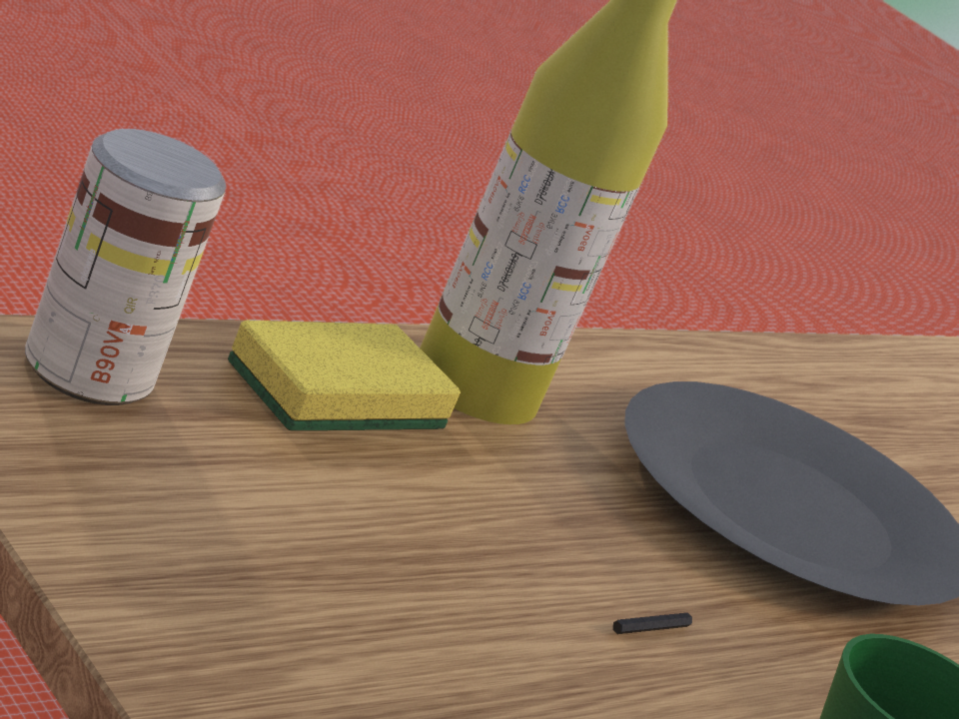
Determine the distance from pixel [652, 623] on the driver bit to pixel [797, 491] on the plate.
23.2 centimeters.
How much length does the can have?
13.3 centimeters.
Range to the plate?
124.3 centimeters.
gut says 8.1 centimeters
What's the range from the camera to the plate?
124.3 centimeters.
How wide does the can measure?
6.5 centimeters.
